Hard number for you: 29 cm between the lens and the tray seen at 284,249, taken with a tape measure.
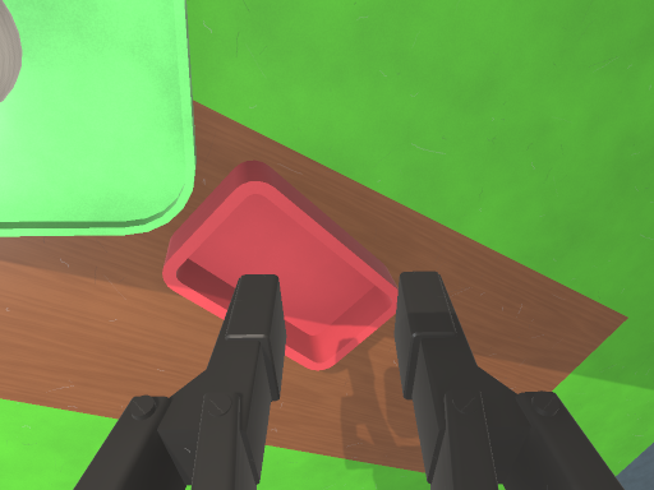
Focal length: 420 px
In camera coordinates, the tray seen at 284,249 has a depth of 29 cm.
